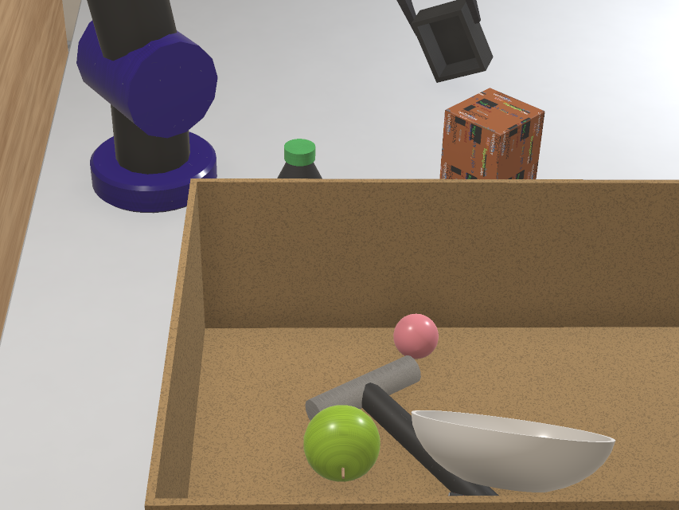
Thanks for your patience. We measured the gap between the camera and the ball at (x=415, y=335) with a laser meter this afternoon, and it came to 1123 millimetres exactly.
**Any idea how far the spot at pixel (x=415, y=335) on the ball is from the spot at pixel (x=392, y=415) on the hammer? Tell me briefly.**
Straight line: 101 millimetres.

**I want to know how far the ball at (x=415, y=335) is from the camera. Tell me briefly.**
From what you told me, 1123 millimetres.

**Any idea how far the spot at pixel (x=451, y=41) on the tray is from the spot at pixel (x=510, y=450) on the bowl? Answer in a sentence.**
It comes to 848 millimetres.

